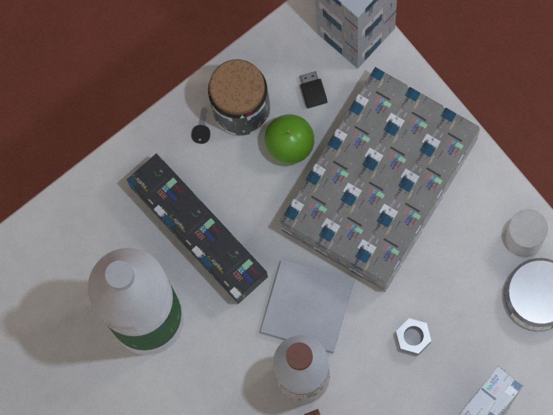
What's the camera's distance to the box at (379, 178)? 244 cm
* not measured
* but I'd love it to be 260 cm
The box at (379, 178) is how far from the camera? 244 cm
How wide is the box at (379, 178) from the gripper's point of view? 15 cm
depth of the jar 242 cm
